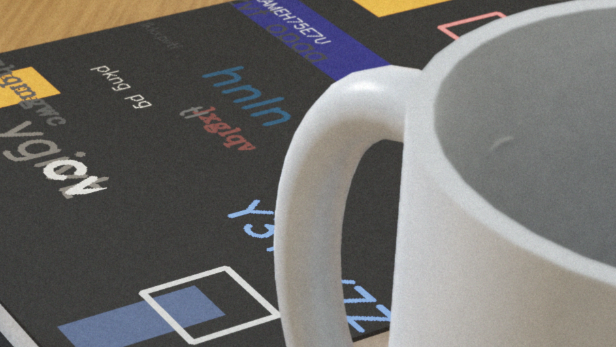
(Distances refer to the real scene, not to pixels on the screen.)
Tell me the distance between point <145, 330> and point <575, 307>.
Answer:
15.7 centimetres
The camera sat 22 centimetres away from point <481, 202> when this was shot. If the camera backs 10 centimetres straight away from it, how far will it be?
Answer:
32 centimetres
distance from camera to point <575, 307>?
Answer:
21 centimetres
